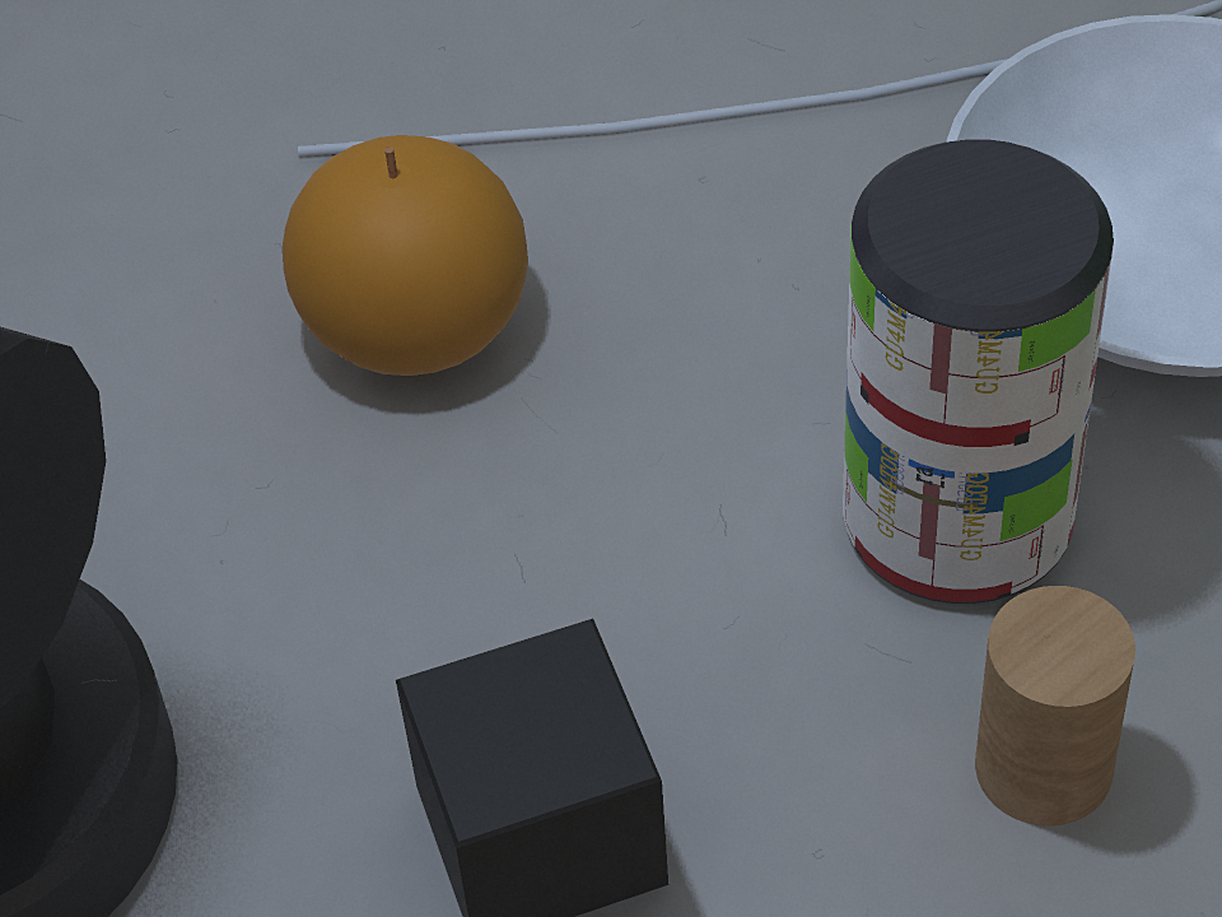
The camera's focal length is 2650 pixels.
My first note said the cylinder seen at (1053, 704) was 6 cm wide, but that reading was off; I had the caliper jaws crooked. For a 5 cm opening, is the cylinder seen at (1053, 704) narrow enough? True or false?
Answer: True
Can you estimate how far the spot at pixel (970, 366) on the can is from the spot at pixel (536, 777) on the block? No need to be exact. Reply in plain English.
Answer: The distance is about 15 cm.
